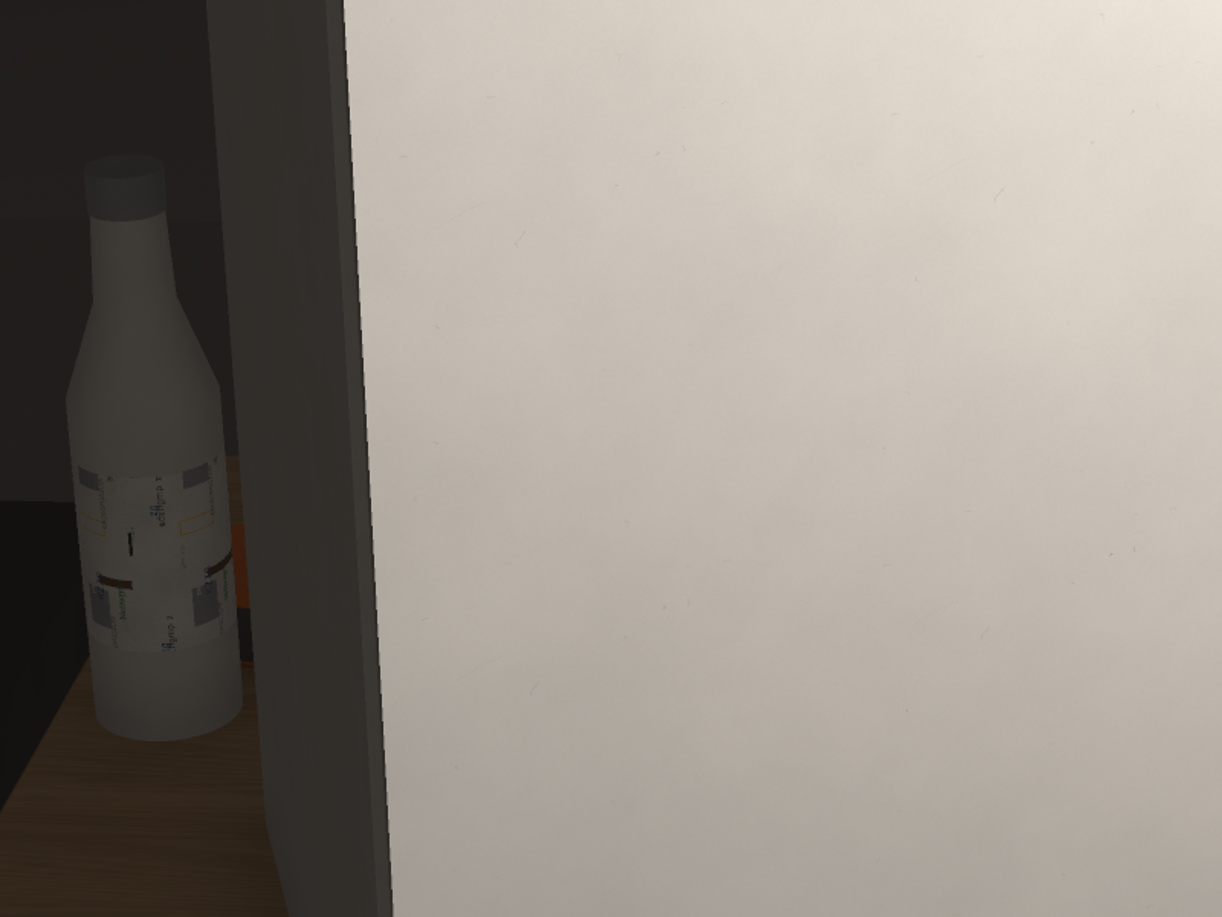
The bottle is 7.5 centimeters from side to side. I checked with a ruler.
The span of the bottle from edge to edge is 7.5 centimeters.
